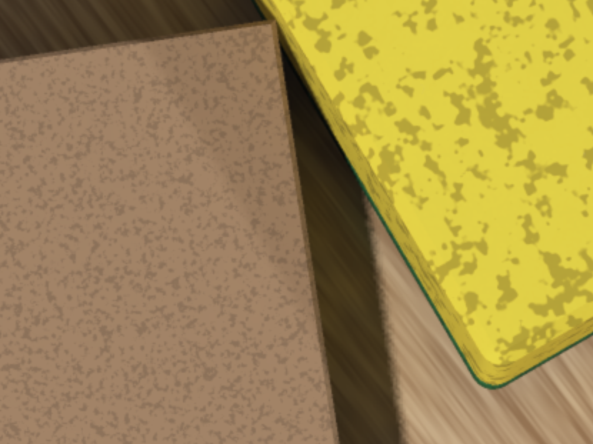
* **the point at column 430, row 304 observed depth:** 23.9 inches
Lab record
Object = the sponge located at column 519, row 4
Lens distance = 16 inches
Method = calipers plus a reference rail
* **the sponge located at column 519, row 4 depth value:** 16 inches
